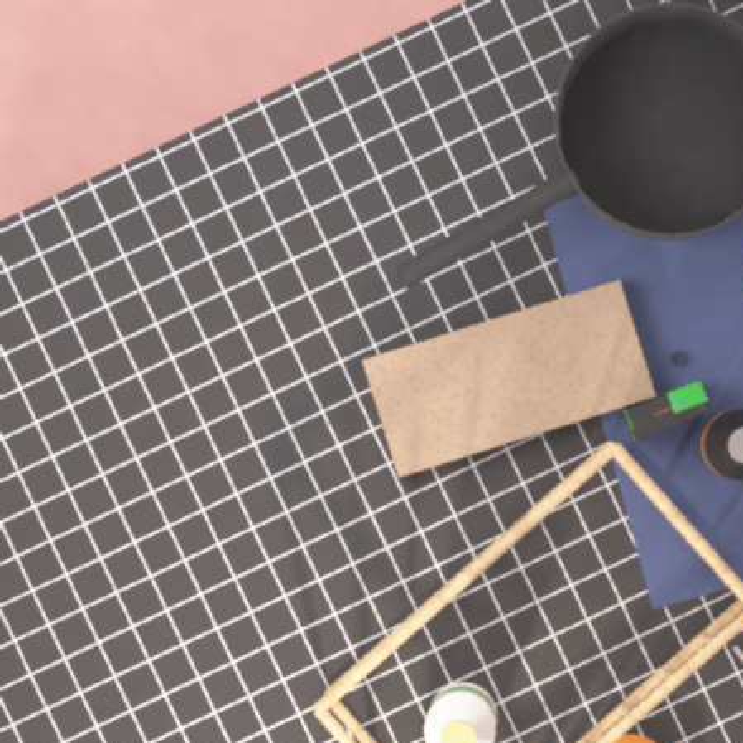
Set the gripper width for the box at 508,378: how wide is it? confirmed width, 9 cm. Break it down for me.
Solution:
Physical span ≈ 9.0 cm (from the question)
Answer: 9.0 cm
